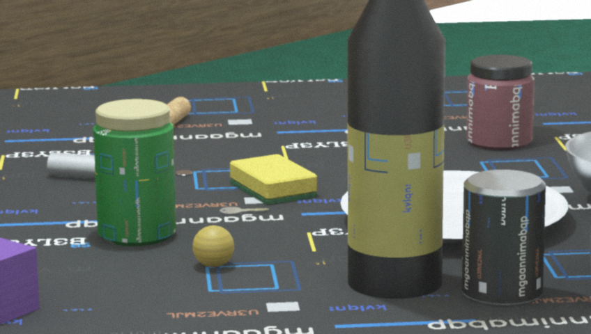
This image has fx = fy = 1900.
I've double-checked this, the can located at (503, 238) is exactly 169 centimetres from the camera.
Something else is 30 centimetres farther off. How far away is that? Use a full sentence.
That would be 199 centimetres.
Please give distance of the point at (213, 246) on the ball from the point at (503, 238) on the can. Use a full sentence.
A straight line from the point at (213, 246) on the ball to the point at (503, 238) on the can would be 29 centimetres long.
